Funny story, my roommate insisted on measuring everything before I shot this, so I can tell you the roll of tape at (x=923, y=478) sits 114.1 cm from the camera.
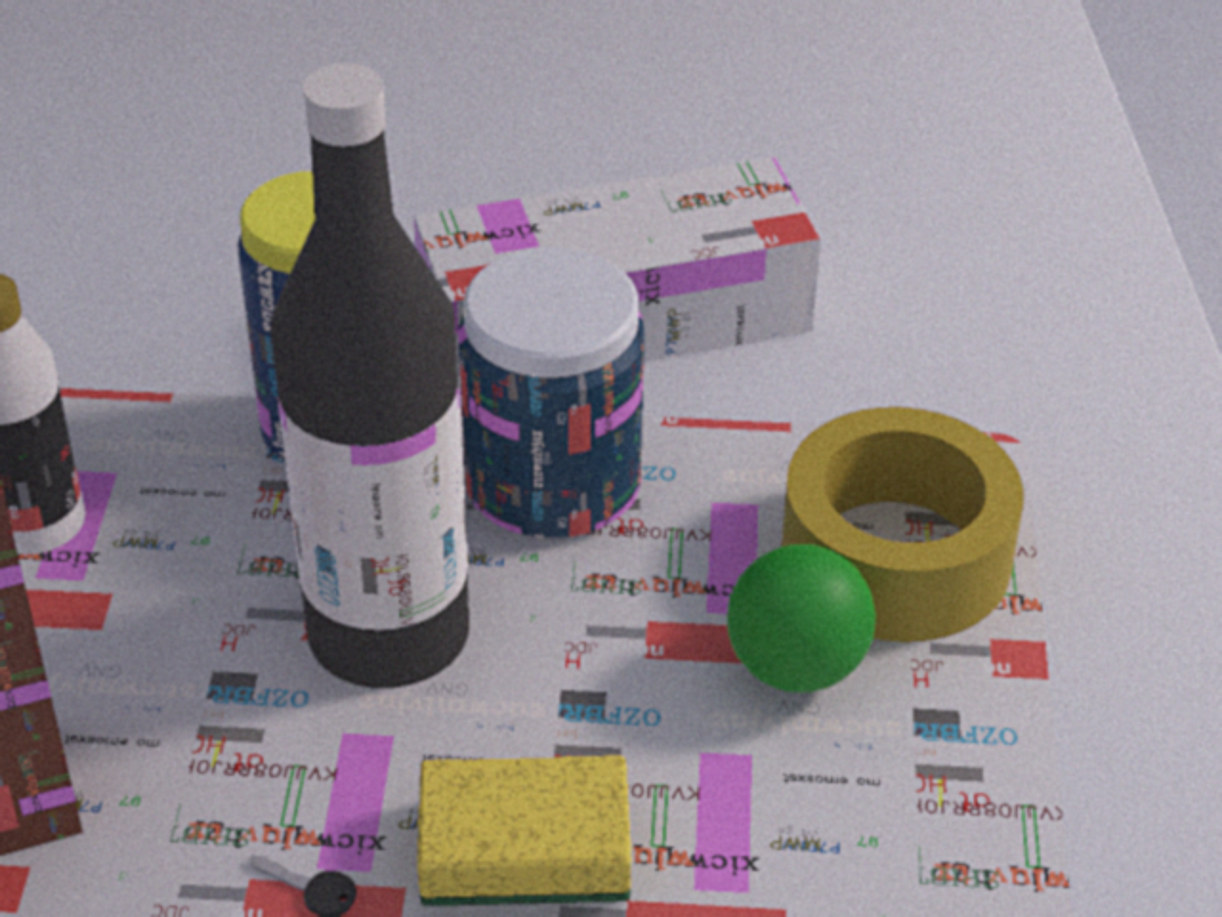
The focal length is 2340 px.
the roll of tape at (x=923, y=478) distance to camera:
114.1 cm
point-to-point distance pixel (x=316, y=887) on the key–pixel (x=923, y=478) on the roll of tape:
36.1 cm
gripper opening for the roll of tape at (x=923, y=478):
10.8 cm
